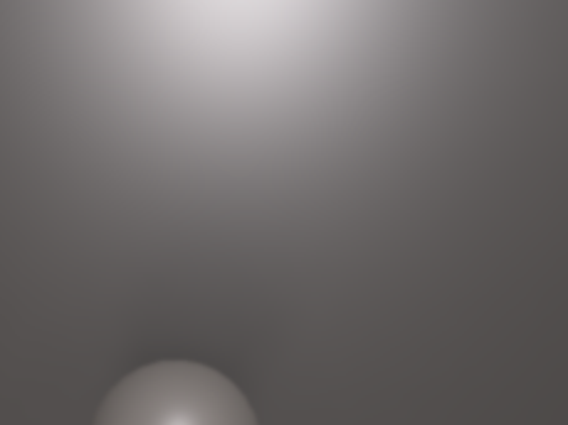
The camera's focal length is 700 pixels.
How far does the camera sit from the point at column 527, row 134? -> Approx. 284 millimeters.
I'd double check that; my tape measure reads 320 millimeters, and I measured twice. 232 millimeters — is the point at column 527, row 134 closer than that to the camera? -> No.
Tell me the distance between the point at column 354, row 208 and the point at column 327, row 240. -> Approx. 18 millimeters.
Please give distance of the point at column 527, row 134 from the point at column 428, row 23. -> Approx. 65 millimeters.
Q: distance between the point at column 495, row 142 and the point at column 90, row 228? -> Approx. 179 millimeters.
